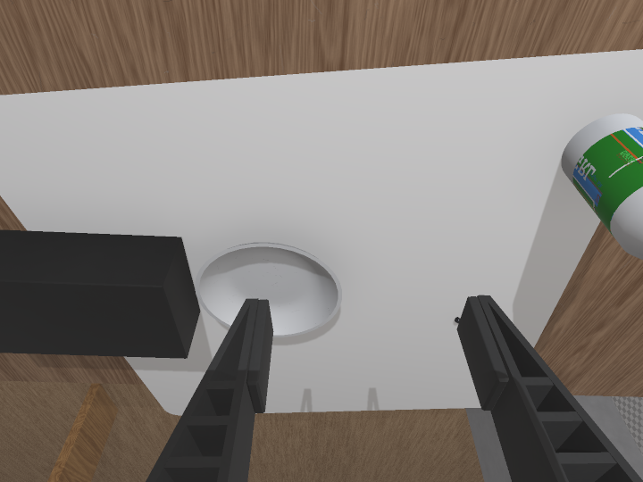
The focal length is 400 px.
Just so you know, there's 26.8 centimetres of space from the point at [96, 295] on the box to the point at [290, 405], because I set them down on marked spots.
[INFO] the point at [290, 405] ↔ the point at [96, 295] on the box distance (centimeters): 26.8
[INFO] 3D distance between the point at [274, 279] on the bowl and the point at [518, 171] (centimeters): 17.4
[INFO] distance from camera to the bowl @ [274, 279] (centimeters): 29.3
